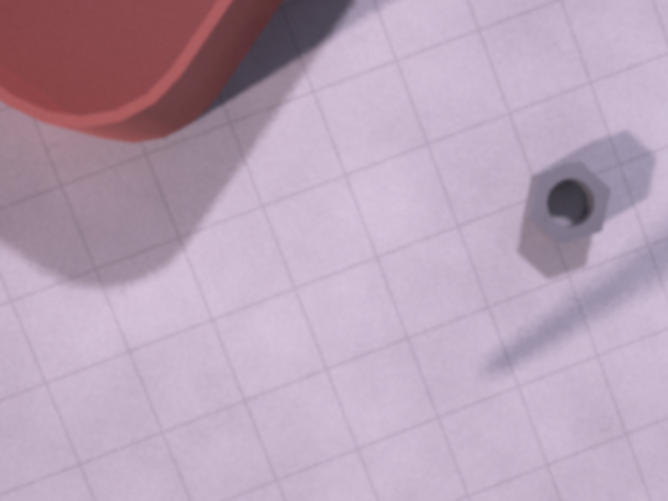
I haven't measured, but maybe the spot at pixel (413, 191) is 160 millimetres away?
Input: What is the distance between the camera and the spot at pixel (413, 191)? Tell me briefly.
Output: About 183 millimetres.
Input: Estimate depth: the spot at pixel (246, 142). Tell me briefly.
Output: Somewhere near 184 millimetres.
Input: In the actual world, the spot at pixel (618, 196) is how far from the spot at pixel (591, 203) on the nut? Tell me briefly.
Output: Around 10 millimetres, point to point.
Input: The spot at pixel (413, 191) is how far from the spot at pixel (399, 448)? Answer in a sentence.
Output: That's roughly 59 millimetres.
